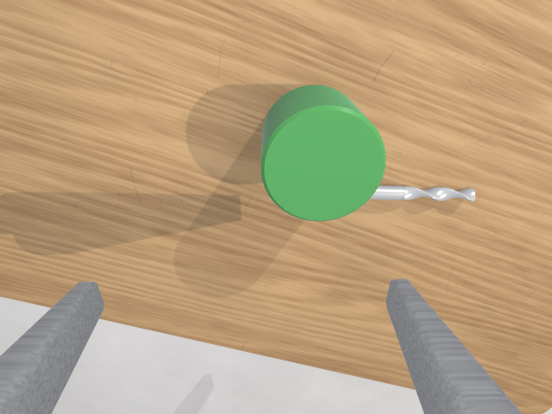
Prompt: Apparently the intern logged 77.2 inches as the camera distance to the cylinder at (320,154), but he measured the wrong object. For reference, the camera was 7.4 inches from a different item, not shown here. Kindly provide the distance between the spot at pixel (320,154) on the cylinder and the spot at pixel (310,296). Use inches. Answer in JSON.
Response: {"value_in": 4.7}

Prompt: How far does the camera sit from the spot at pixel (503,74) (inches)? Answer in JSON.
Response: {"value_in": 6.1}

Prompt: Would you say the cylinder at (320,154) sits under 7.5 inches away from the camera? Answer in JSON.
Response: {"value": true}

